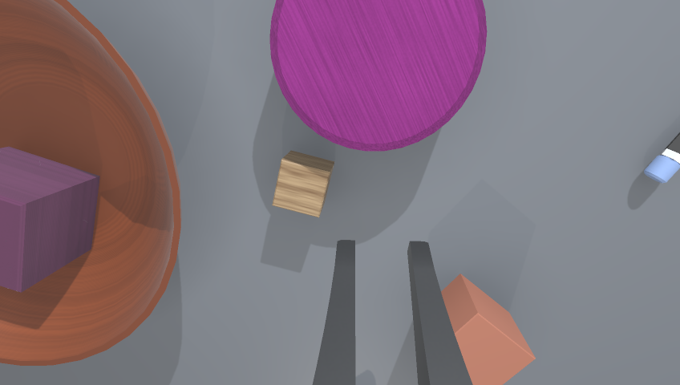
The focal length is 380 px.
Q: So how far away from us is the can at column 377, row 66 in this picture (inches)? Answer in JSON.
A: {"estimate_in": 5.8}
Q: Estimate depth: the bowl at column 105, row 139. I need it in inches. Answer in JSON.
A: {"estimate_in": 7.8}
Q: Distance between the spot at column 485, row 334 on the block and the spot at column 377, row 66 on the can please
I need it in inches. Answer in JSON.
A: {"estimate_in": 5.1}
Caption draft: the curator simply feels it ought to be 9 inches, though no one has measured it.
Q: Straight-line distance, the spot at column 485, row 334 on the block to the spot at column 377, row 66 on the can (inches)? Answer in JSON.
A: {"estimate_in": 5.1}
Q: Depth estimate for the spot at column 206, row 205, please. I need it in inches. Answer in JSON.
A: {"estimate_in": 8.3}
